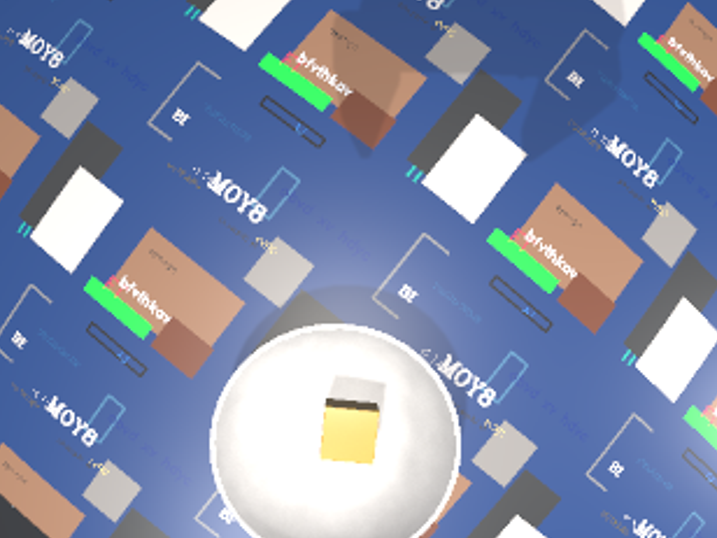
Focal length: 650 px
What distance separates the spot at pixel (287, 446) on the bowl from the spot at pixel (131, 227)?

Roughly 18.1 centimetres

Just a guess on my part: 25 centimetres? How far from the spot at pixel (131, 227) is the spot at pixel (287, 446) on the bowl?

Roughly 18.1 centimetres

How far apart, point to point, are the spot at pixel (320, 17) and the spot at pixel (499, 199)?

Roughly 17.5 centimetres

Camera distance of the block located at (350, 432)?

Roughly 38.4 centimetres

